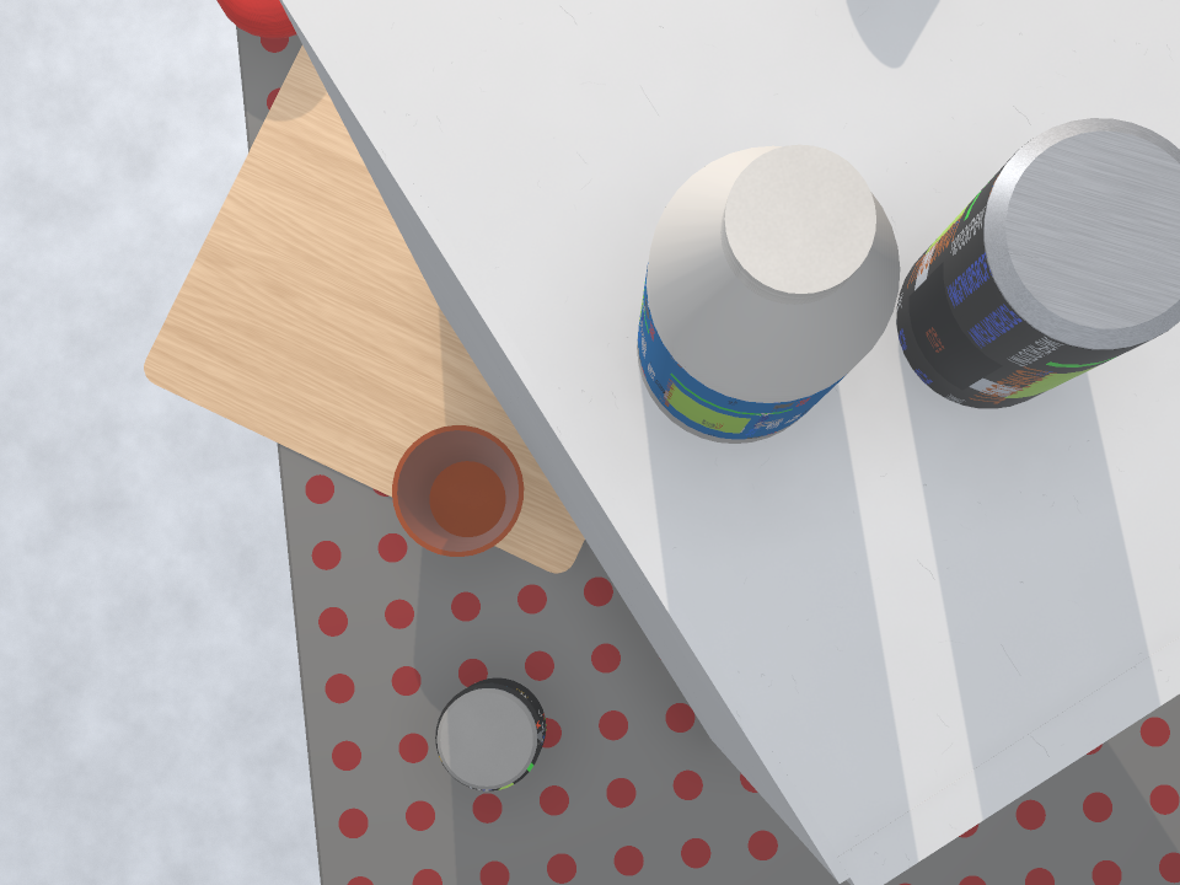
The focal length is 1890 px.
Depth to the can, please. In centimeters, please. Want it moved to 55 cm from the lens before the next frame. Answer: ~42.2 cm
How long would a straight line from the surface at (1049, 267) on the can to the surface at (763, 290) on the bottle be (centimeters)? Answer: ~8.1 cm
